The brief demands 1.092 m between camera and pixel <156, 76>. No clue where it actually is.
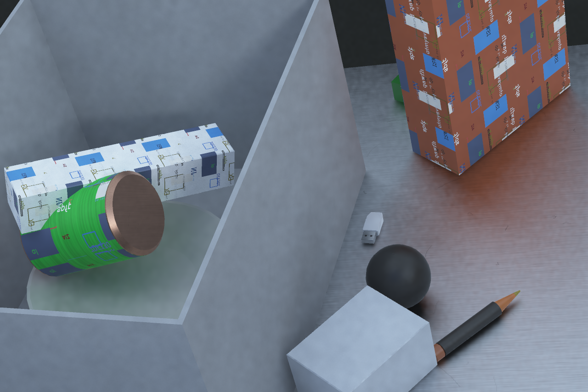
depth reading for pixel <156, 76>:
1.262 m
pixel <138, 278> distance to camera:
1.158 m
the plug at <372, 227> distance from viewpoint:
1.21 m
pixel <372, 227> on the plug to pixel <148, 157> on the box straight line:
0.223 m
